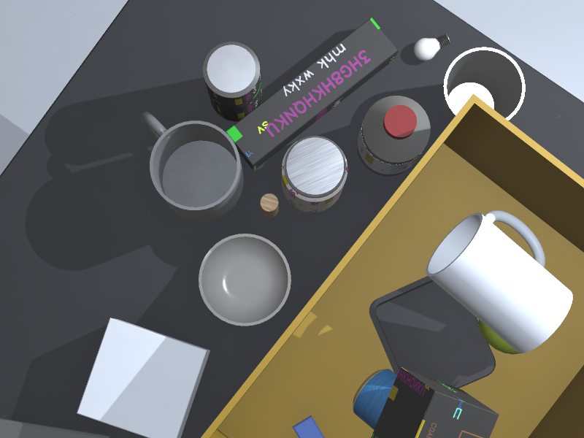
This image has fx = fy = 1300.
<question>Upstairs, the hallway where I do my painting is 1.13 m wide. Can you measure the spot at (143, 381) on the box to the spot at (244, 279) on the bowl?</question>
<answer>About 0.15 m</answer>
